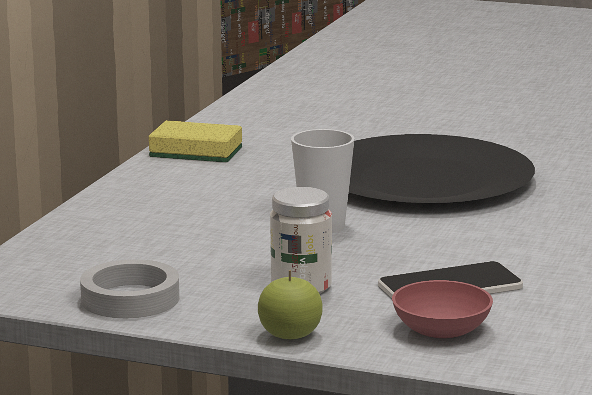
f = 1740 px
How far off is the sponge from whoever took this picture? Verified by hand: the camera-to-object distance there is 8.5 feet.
8.5 feet.

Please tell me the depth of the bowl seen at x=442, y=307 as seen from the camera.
6.7 feet.

